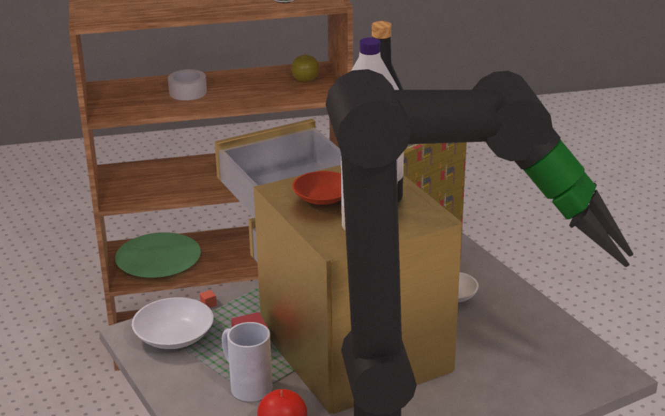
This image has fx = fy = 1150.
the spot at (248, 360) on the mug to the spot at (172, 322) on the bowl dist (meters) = 0.3
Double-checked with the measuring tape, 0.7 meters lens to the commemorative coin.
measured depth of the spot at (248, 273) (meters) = 3.4
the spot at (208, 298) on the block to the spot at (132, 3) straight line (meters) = 1.2
